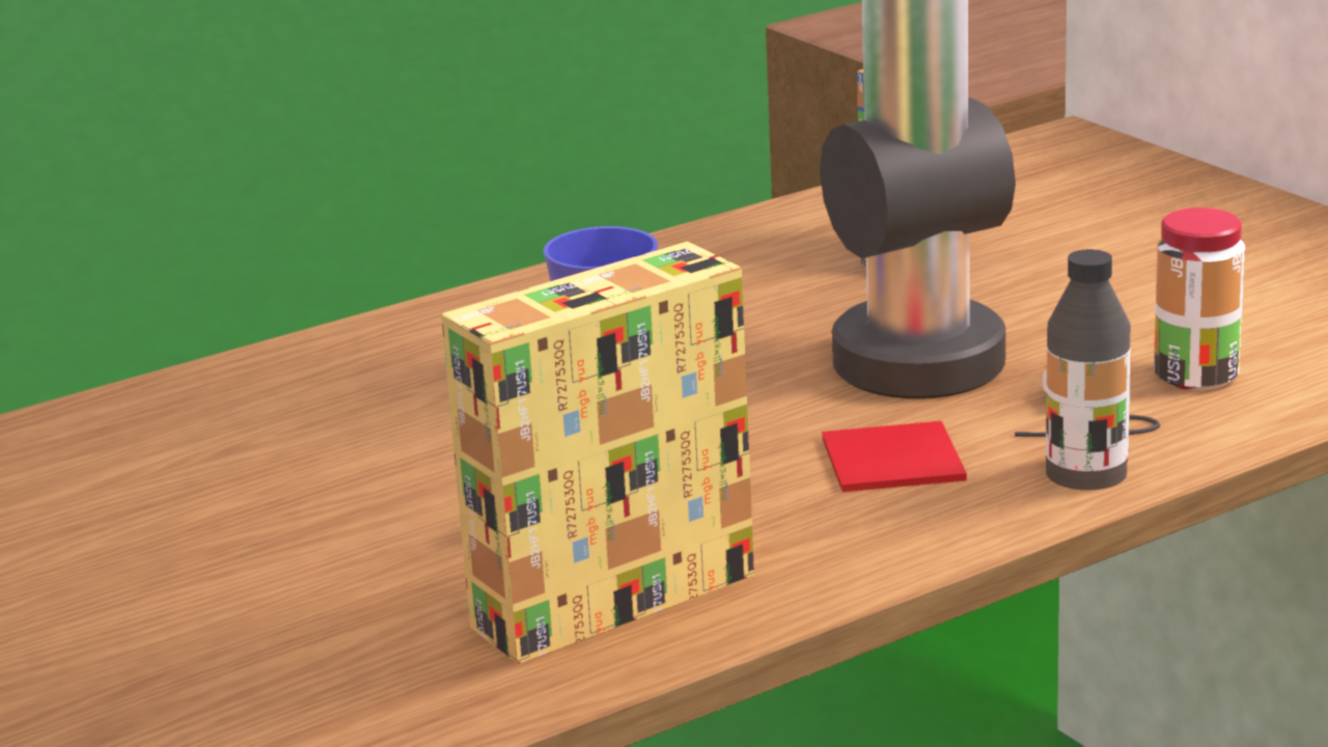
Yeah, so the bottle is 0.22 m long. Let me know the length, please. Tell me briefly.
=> 0.22 m end to end.
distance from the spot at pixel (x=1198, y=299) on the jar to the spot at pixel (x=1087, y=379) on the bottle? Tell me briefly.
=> Straight line: 0.24 m.
